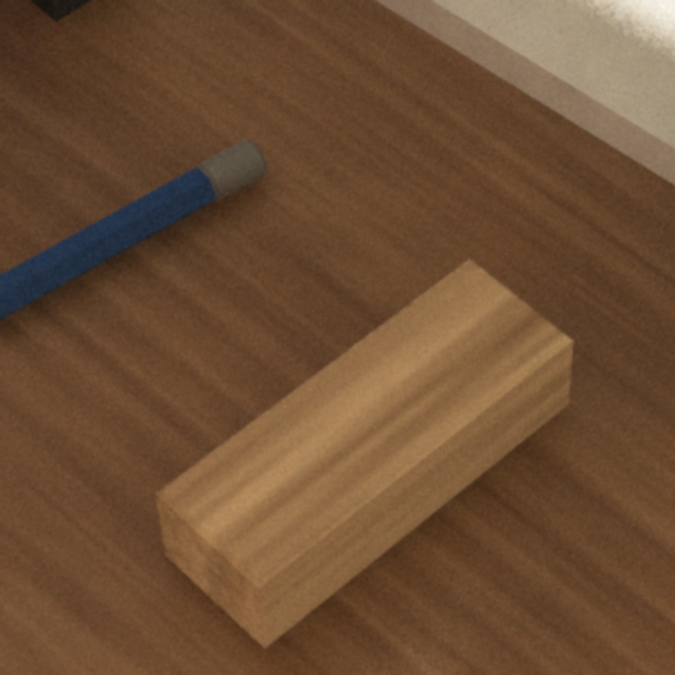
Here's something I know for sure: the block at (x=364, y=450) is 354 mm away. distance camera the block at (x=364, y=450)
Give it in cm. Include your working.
Distance ≈ 35.4 cm, as given
There's nothing to calculate: the depth is 35.4 cm.
